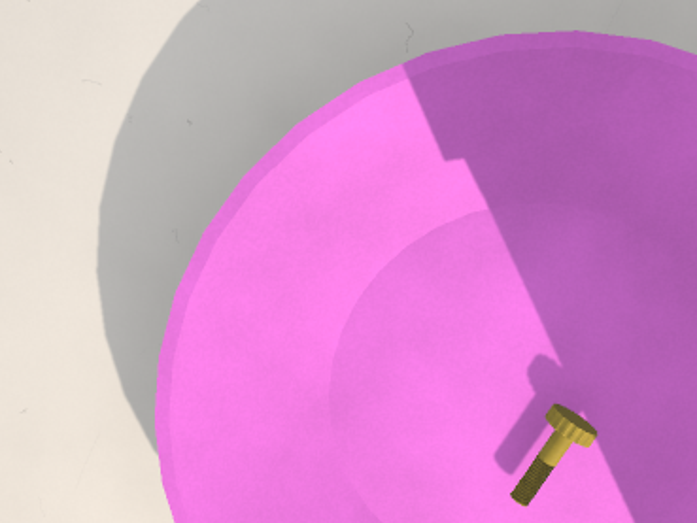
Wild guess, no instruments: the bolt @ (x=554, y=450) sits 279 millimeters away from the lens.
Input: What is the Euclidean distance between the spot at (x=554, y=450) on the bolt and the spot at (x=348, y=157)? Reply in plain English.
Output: I get 81 millimeters.
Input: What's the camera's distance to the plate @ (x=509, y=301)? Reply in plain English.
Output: Roughly 207 millimeters.
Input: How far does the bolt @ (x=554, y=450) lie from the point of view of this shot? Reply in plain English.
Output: 206 millimeters.
